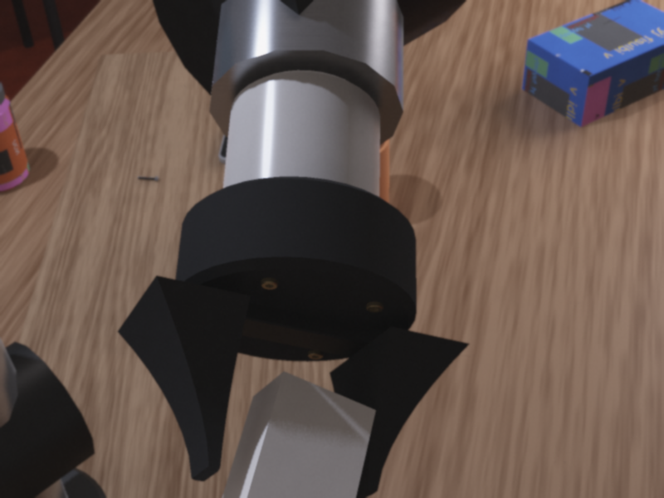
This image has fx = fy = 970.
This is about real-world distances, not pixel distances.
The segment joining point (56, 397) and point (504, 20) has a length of 845 mm.
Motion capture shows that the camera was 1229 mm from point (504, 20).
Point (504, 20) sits 1229 mm from the camera.
